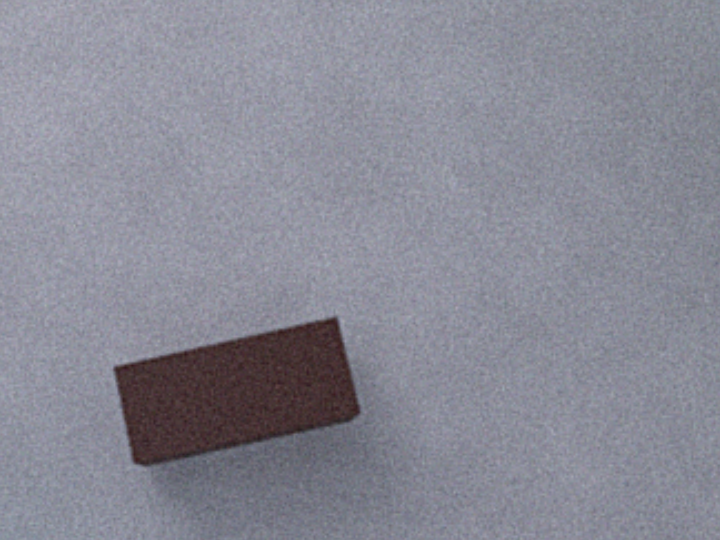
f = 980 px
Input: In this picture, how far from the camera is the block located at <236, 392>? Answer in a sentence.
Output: Its depth is about 44.2 cm.
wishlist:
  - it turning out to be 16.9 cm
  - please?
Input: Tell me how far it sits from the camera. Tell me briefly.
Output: 44.2 cm.
